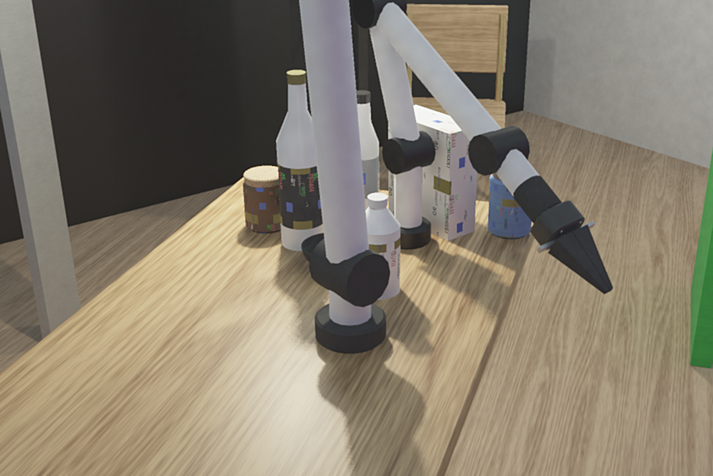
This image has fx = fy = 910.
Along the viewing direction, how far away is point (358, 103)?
~1614 mm
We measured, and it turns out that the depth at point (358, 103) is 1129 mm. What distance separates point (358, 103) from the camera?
1129 mm
